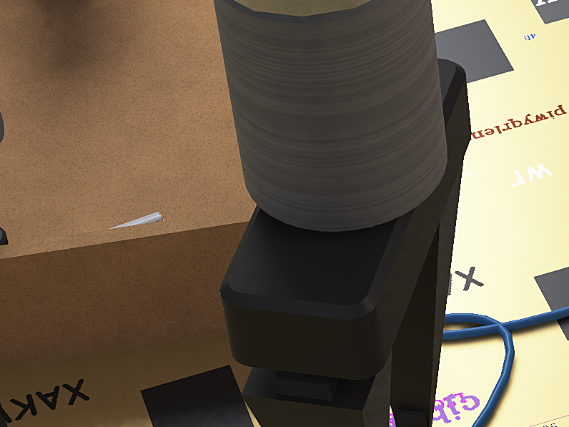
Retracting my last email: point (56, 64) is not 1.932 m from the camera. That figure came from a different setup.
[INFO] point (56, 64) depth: 1.619 m
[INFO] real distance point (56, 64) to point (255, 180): 0.88 m
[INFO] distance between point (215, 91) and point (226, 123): 0.029 m
